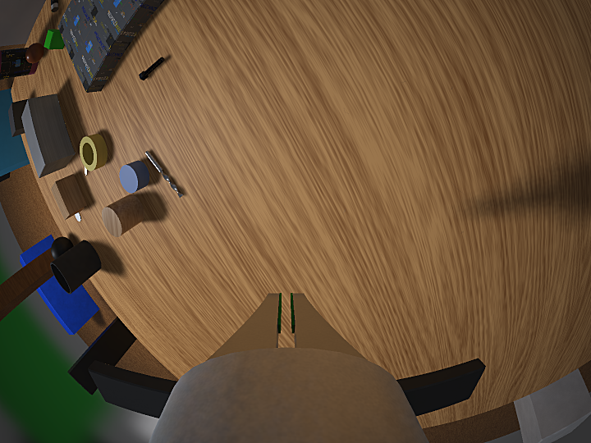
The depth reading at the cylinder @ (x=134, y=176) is 243 mm.
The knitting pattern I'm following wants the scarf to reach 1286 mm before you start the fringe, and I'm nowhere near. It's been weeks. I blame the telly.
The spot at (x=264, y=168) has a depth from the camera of 227 mm.
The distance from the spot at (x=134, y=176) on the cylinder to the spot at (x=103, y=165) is 91 mm.
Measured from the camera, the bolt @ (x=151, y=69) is 198 mm away.
